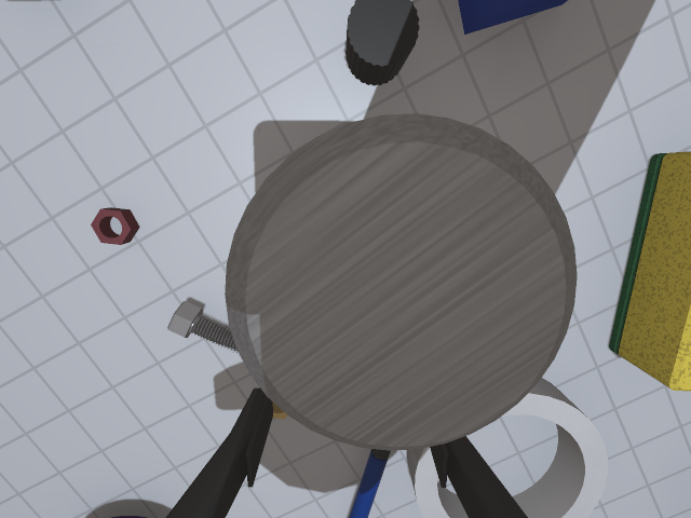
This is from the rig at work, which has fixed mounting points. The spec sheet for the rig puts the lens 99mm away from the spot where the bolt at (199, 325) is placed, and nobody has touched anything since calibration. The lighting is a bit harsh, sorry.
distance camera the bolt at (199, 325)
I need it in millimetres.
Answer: 99mm
